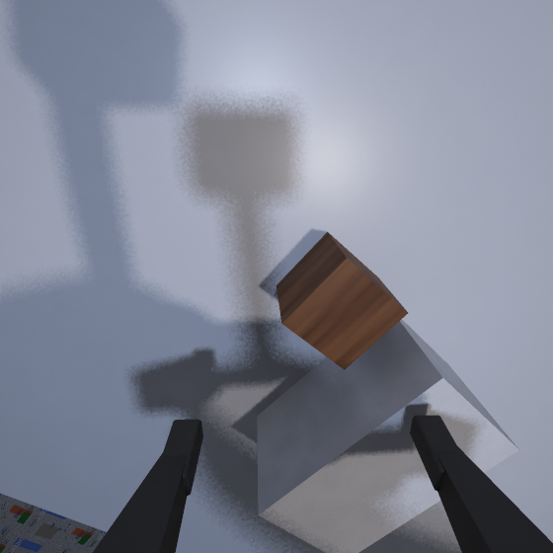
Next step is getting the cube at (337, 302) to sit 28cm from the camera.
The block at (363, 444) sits 13cm from the camera.
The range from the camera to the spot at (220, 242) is 15cm.
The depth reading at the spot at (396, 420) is 13cm.
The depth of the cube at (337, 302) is 13cm.
